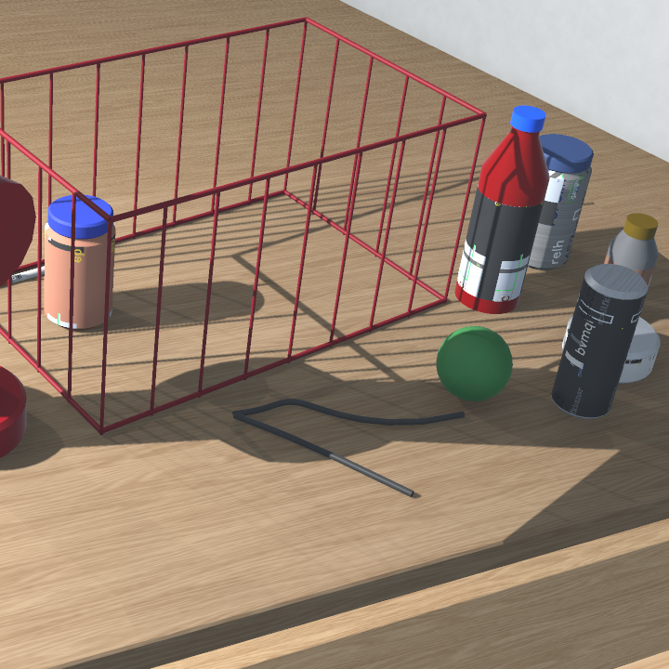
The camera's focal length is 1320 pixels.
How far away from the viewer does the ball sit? 1133 millimeters
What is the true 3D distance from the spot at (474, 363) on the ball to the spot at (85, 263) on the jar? 351 millimeters
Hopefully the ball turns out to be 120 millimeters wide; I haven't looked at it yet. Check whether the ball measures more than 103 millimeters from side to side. nope
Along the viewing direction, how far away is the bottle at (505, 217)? 1240 millimeters
